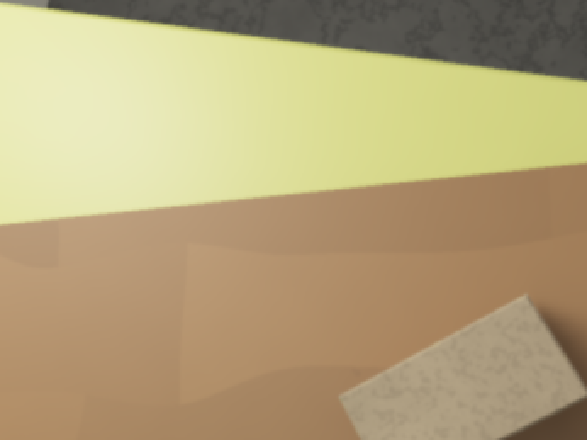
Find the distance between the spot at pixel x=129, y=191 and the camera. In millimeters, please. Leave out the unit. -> 300
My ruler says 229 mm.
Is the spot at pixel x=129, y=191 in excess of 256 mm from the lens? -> no
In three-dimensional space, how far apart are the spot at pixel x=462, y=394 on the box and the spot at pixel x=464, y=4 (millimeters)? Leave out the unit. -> 762
